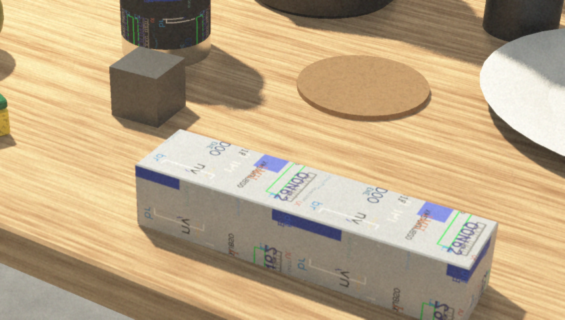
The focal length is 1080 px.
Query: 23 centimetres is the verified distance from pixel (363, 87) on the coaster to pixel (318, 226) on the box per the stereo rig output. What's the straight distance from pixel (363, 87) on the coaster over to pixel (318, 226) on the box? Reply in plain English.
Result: 23 centimetres, going by the figure you gave.
